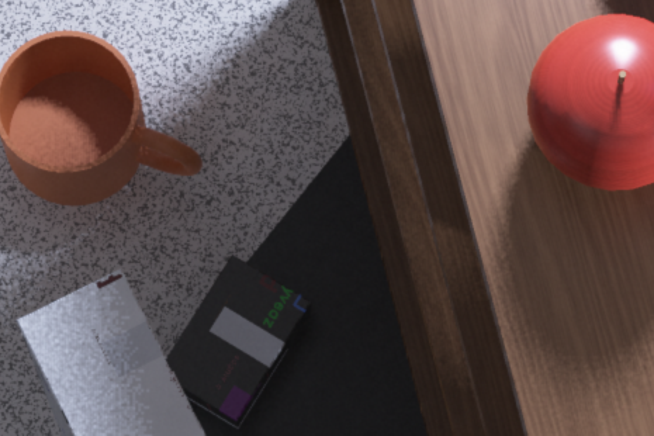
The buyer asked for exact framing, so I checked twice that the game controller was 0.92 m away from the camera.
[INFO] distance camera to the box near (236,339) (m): 2.05
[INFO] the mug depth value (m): 2.1
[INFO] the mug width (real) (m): 0.08
